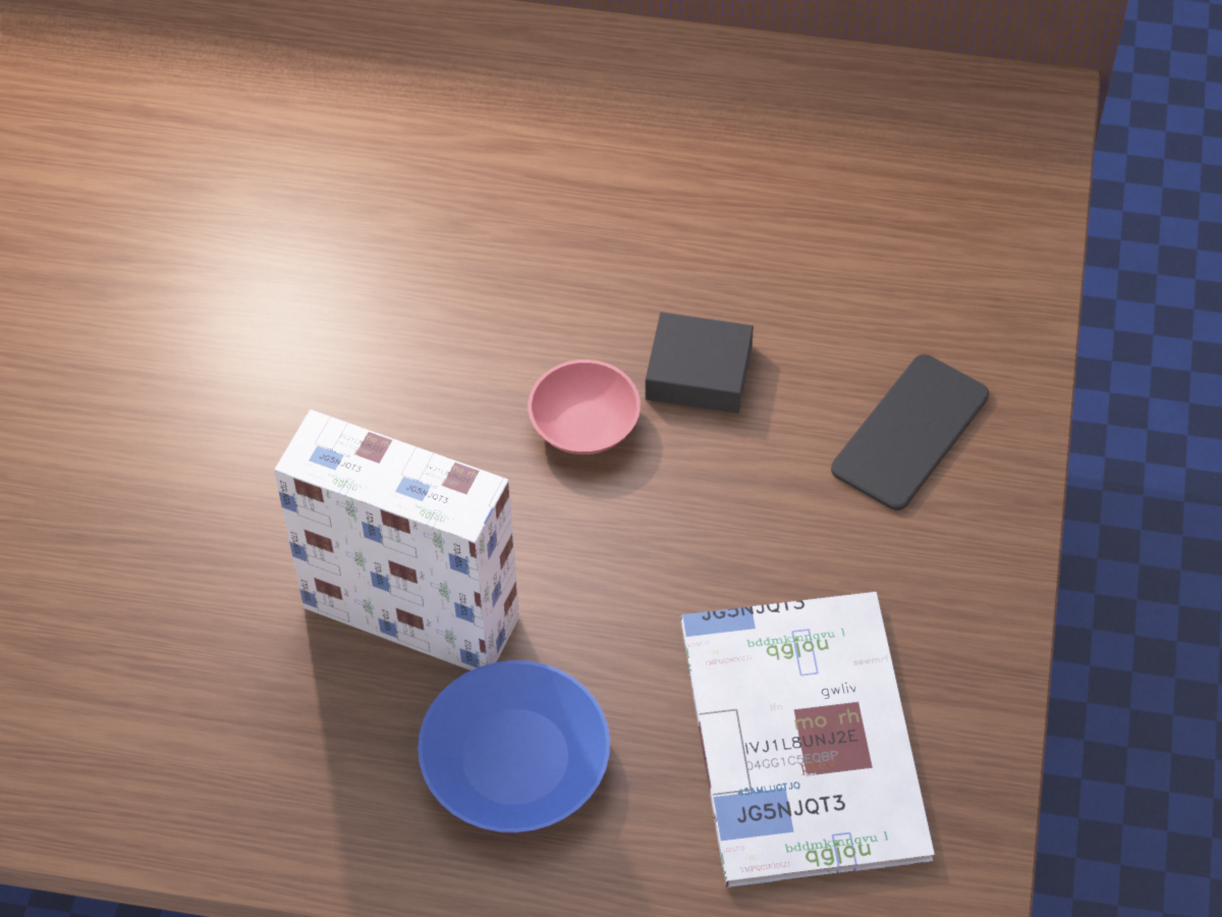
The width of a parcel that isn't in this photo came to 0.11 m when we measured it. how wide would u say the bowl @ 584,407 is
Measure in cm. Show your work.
Depth ≈ 208.5 cm
Edges: (529, 407), (640, 407)
Size in the image = 640 - 529 = 111 px
Focal length ≈ 2500 px
Physical size = depth * size in the image / focal length = 208.5 * 111 / 2500 = 9.3 cm
